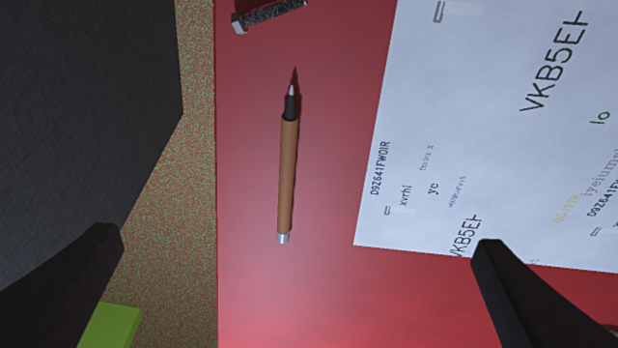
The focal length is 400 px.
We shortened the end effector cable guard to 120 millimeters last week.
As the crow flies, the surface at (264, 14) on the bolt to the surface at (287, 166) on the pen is 94 millimeters.
